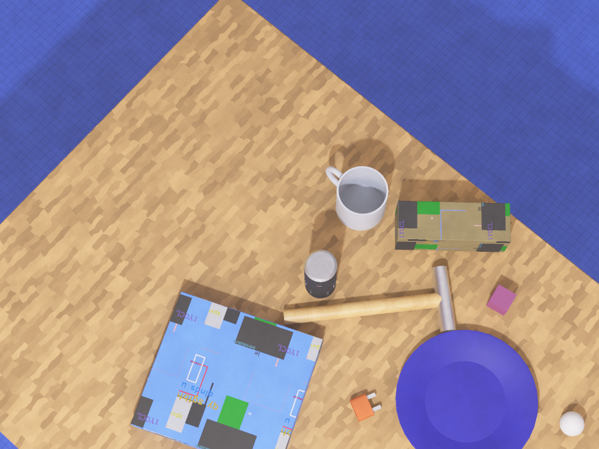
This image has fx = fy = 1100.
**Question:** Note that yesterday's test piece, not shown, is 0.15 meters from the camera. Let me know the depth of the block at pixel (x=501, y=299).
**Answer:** 1.82 meters.

